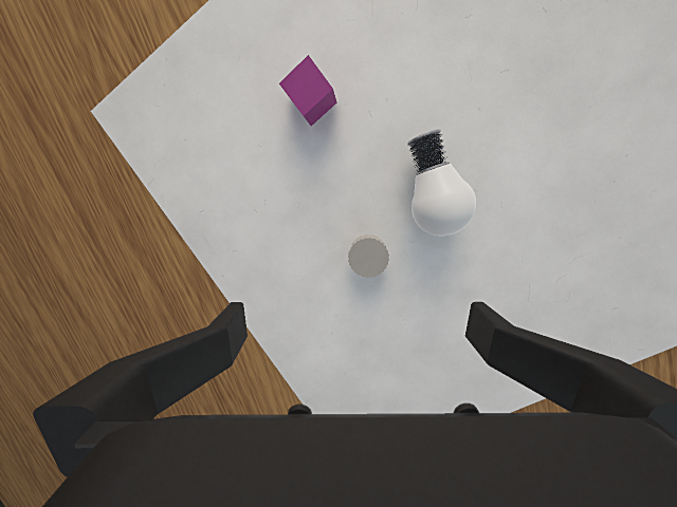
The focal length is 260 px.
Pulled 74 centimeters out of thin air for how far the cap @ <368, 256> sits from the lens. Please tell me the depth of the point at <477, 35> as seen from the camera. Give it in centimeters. That's 19.9 centimeters.
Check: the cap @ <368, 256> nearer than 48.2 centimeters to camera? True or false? True
